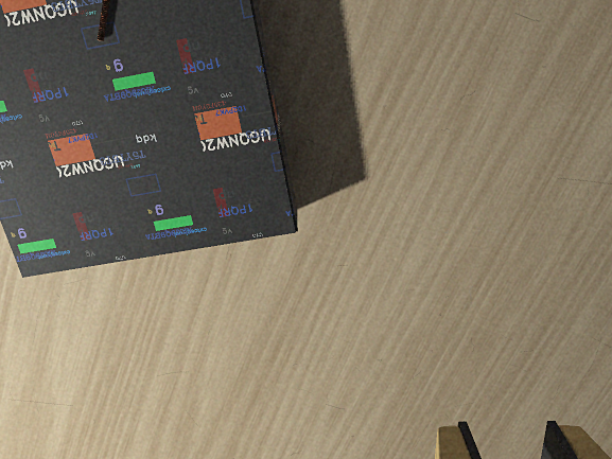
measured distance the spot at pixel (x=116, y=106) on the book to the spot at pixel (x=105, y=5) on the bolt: 0.041 m
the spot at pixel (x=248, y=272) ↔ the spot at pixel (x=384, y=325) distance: 0.078 m
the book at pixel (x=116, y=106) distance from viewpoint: 0.278 m
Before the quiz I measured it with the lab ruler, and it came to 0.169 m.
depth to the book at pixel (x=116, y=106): 0.169 m
